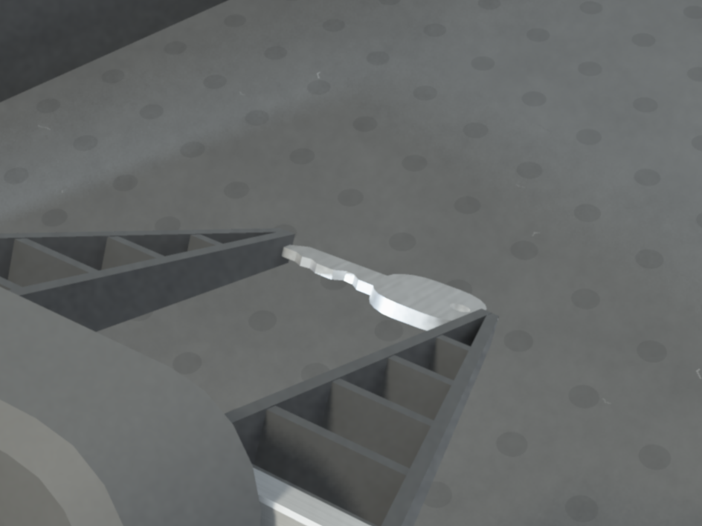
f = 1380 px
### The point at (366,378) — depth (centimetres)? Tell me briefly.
Approximately 21.2 cm.

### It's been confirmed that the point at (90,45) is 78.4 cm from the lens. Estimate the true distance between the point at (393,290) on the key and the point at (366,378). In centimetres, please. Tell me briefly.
Straight line: 4.5 cm.

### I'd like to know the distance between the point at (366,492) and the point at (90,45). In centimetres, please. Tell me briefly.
Straight line: 65.1 cm.

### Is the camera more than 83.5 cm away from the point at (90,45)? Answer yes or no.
No

